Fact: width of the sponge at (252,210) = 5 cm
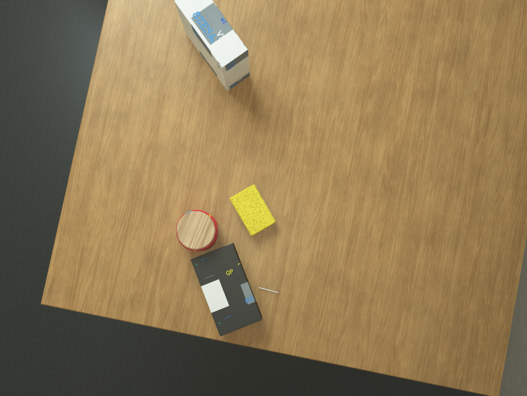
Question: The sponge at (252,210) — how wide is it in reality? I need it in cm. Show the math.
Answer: True size ≈ 5.0 cm (your figure)
So the width is 5.0 cm.
